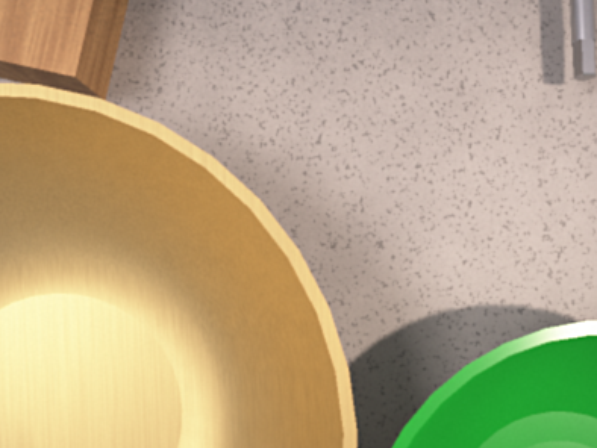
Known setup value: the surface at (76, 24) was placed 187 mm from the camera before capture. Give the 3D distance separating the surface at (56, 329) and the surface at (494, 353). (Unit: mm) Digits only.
125

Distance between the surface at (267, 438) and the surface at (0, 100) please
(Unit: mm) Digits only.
108

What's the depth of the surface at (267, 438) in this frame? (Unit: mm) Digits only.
180

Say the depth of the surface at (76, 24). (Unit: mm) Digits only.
187

